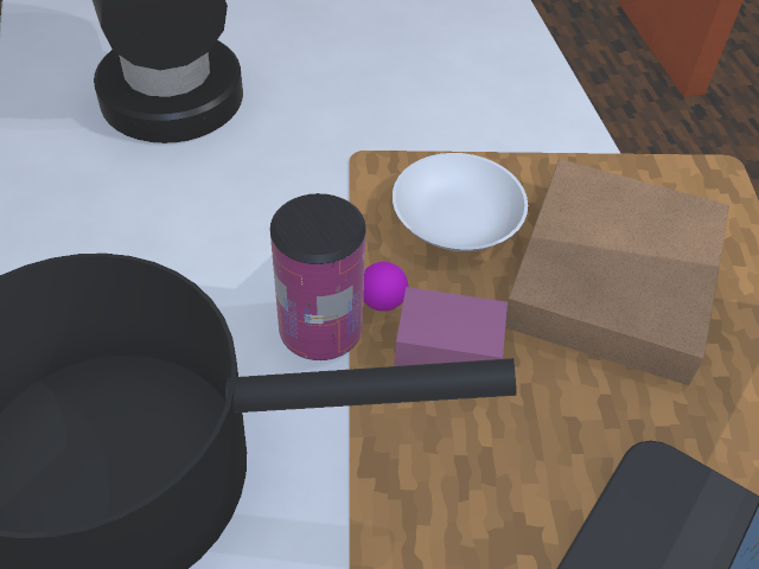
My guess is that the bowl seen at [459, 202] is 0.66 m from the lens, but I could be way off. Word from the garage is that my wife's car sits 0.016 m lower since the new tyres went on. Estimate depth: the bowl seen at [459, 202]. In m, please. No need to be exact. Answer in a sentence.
The camera is 0.78 m from the bowl seen at [459, 202].
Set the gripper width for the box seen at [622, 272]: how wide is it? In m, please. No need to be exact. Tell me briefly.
roughly 0.15 m
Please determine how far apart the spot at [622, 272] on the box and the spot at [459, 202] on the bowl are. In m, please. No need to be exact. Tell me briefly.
About 0.16 m.
